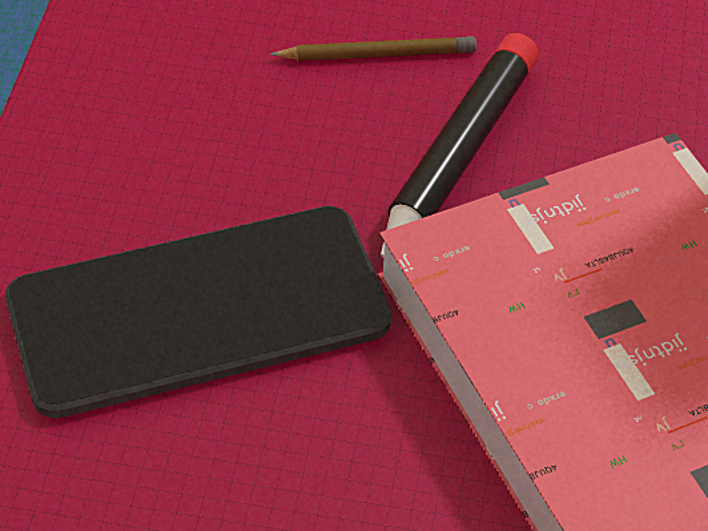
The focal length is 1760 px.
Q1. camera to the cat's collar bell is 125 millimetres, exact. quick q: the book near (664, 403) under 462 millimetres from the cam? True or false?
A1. false

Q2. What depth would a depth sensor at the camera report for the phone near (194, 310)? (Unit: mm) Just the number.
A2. 728

